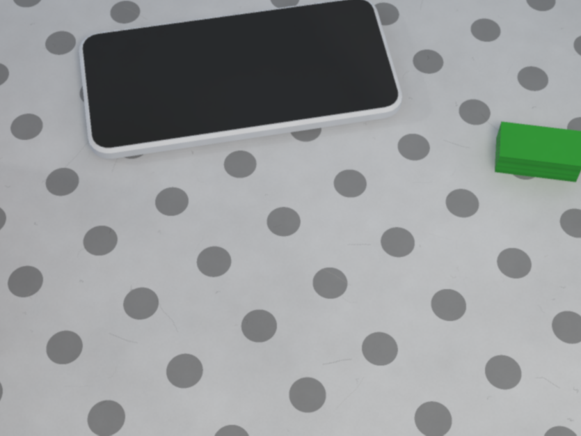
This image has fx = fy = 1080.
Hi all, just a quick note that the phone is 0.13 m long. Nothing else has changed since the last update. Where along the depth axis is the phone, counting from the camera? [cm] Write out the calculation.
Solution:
True size: about 13.0 cm (given)
Edges: (84, 98), (389, 55)
Size in pixels = sqrt((389 - 84)^2 + (98 - 55)^2) = 308 px
Distance = focal length * true size / size in pixels = 1080 * 13.0 / 308 = 45.6 cm
